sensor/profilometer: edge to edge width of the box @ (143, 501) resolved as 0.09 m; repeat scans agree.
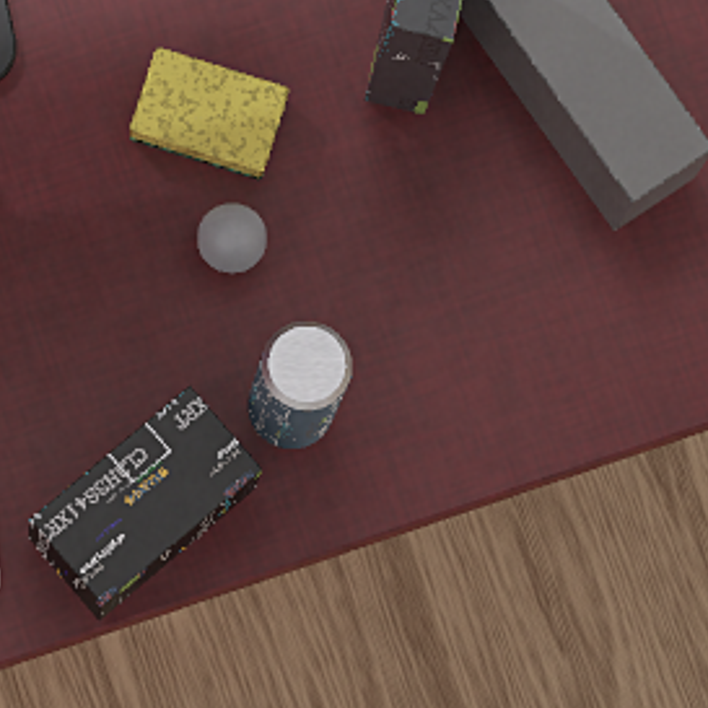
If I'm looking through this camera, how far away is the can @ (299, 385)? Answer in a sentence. It's 3.11 m away.
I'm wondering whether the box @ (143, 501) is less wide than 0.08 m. Nope
